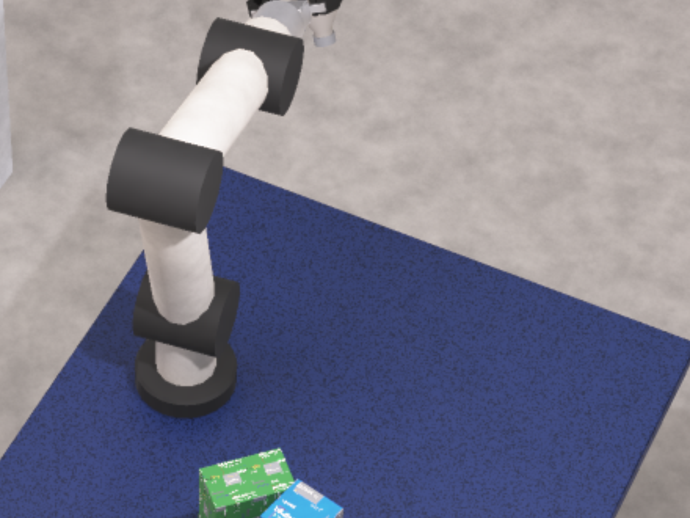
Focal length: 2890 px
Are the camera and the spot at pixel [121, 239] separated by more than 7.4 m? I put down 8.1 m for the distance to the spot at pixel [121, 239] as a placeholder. No.
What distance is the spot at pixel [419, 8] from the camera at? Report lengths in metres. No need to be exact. Estimated at 5.1 m.
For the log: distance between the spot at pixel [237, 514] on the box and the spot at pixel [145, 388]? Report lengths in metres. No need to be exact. It's about 0.3 m.
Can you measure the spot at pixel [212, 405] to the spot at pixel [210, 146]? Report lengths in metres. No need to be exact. 0.4 m
